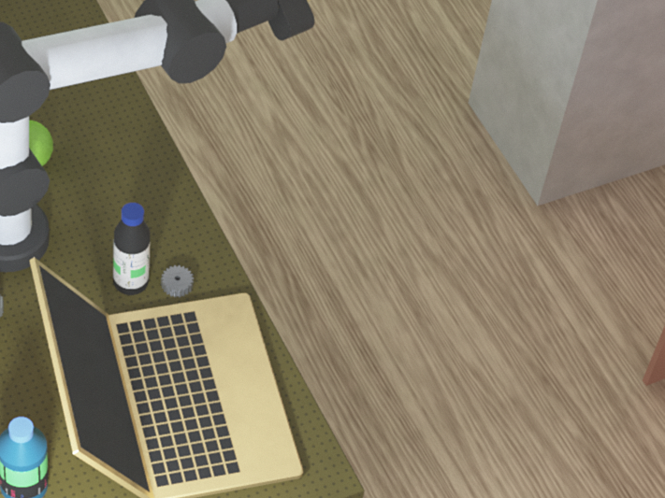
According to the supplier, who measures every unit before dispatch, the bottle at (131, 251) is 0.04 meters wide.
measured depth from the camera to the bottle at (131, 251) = 2.23 meters.
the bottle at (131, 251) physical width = 0.04 meters.
